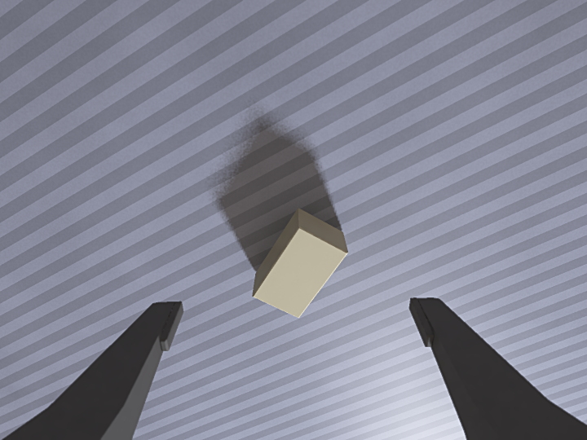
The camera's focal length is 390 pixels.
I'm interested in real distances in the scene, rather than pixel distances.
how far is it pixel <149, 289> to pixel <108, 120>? Looks like 0.076 meters.
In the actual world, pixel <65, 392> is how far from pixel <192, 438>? Approximately 0.163 meters.
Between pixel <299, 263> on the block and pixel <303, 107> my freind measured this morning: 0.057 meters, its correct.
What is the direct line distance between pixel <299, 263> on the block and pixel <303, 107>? You said it's 0.057 meters.
